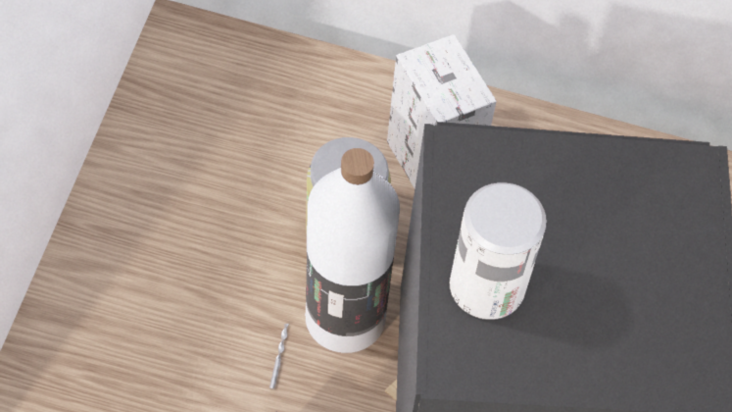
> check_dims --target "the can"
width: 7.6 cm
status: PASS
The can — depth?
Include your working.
Real span = 7.6 cm (given)
Edge pixels: (458, 239), (533, 262)
Apparent span = sqrt((533 - 458)^2 + (262 - 239)^2) = 78 px
Focal length: about 1430 px
Depth = focal length * real span / apparent span = 1430 * 7.6 / 78 = 139.3 cm
